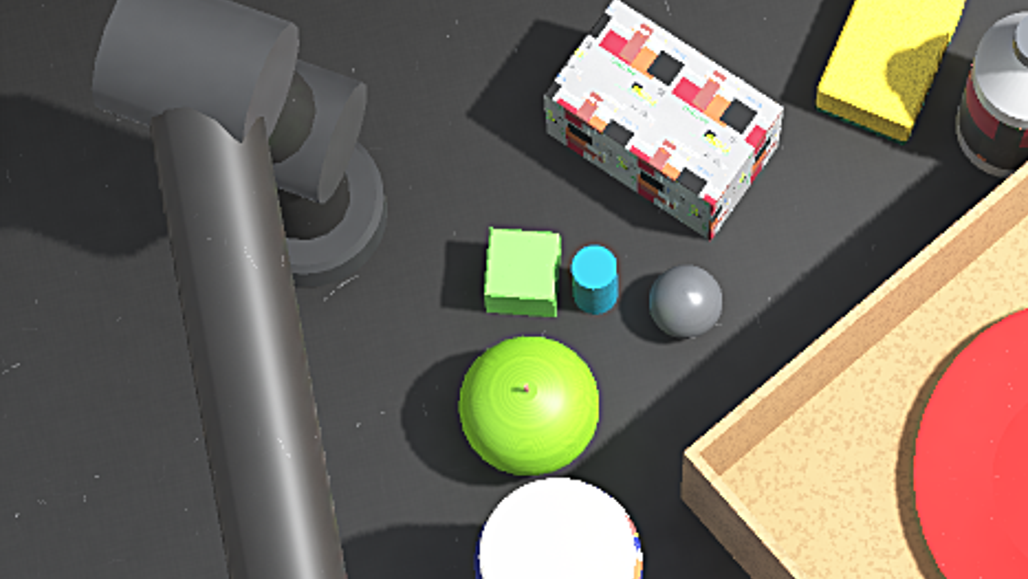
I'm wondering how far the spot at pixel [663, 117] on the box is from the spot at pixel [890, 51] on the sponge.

0.5 feet

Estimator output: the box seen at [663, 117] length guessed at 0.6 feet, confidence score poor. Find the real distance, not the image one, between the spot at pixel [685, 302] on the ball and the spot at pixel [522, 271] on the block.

0.3 feet

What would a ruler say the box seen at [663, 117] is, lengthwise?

0.4 feet

